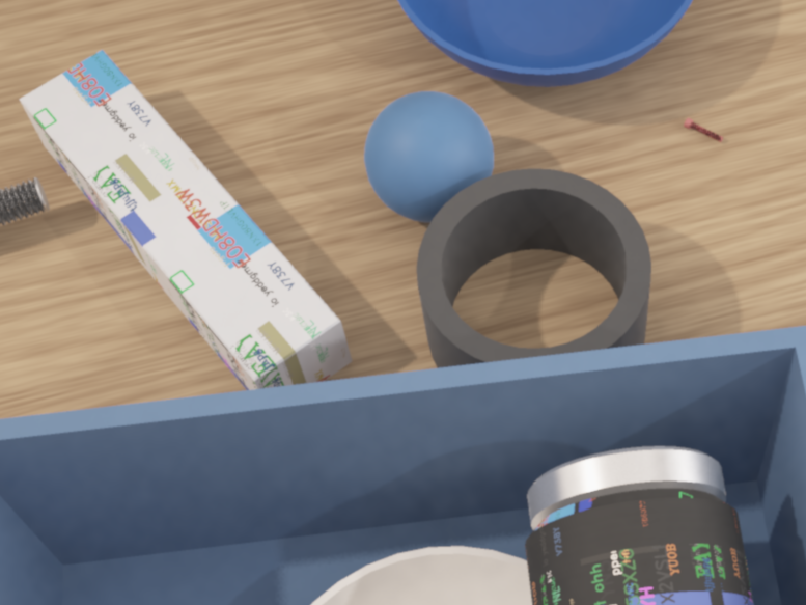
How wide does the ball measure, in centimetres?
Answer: 5.4
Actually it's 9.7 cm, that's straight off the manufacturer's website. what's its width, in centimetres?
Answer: 9.7
